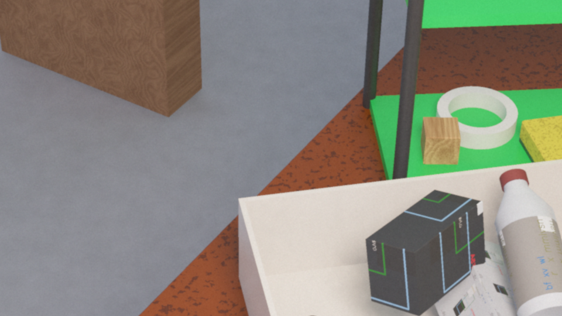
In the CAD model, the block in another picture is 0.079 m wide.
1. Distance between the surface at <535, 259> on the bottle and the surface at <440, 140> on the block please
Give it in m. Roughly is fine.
0.3
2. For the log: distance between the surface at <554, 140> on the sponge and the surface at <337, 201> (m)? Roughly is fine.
0.3
